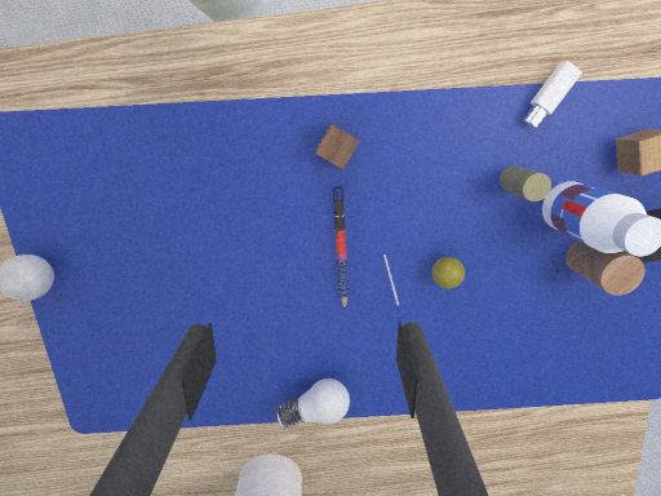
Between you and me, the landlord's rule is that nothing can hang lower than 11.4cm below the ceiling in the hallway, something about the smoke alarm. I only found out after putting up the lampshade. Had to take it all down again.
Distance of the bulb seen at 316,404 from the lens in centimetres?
41.2 cm
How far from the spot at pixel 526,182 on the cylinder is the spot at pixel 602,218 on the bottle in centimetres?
6.2 cm
